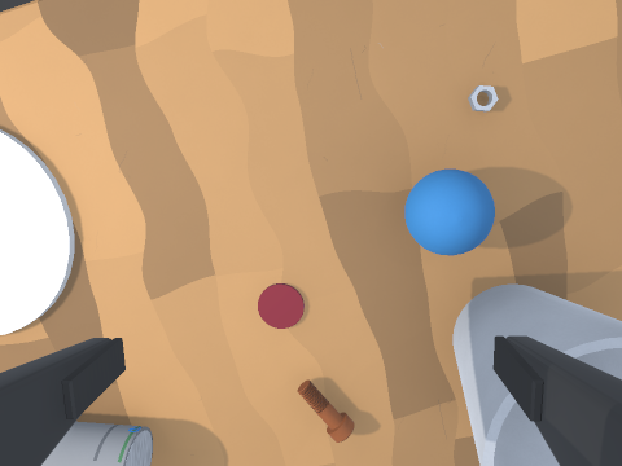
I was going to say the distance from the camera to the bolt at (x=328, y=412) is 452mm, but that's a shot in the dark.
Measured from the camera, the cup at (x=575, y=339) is 119mm away.
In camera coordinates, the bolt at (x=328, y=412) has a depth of 206mm.
